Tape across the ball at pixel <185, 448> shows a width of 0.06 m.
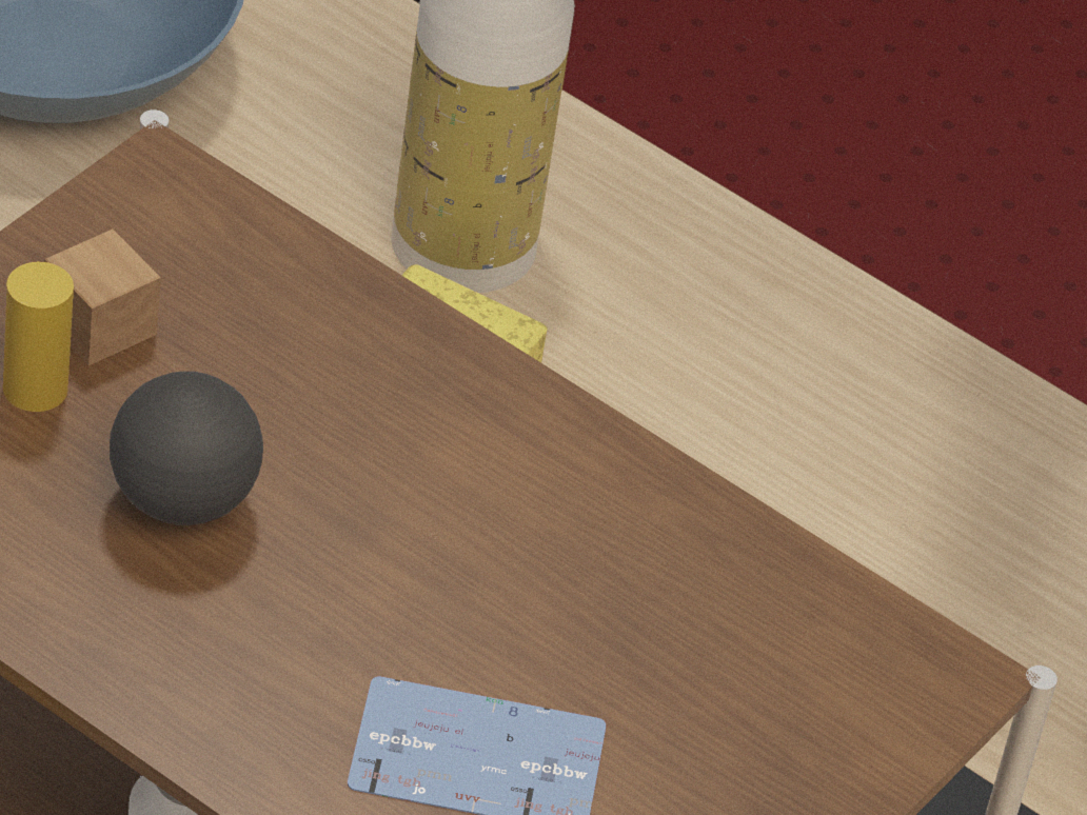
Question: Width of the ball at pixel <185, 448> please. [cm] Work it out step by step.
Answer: Actual span = 6.0 cm (your figure)
So the width is 6.0 cm.
